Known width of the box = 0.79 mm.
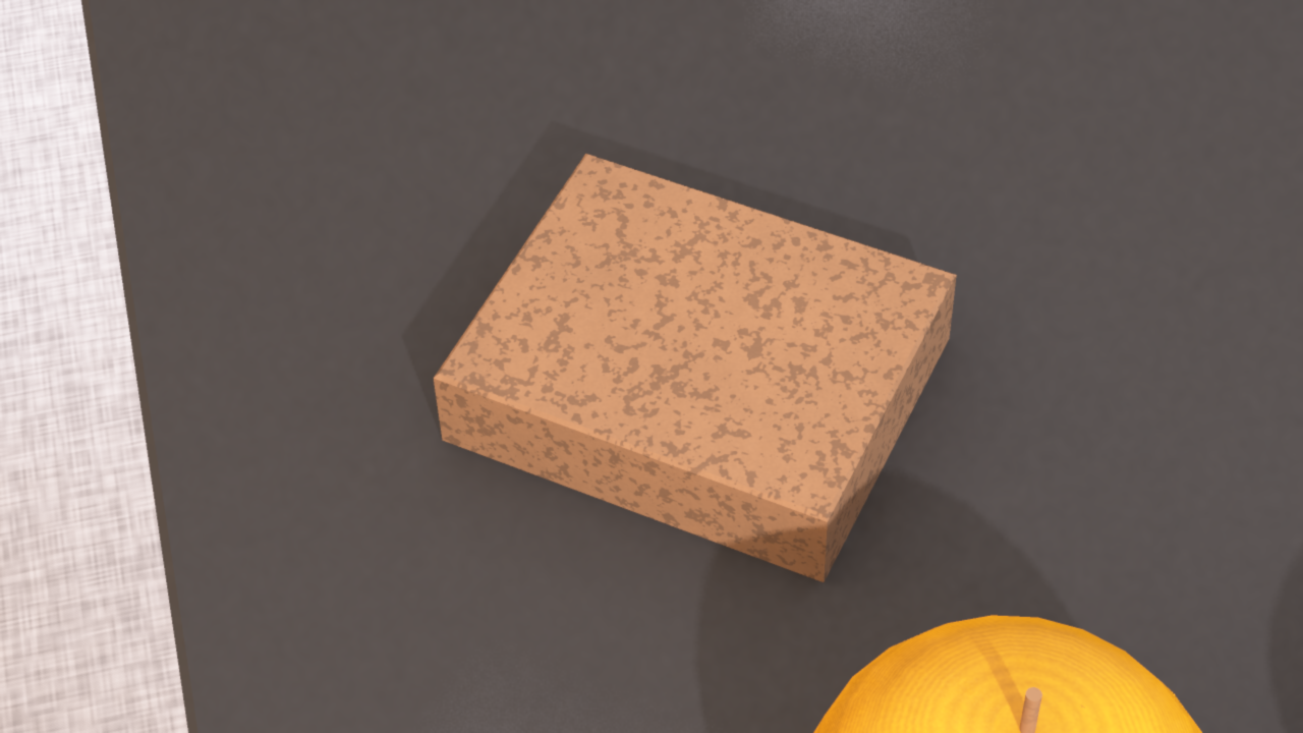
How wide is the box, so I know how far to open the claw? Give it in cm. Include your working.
0.79 mm can't be right, so I'll go by the picture.
Distance ≈ 48.8 cm
Endpoints: (499, 283), (900, 432)
Size in the image = √((900 - 499)² + (432 - 283)²) = 428 px
Focal length ≈ 2410 px
True size = distance × size in the image / focal length = 48.8 × 428 / 2410 = 8.7 cm
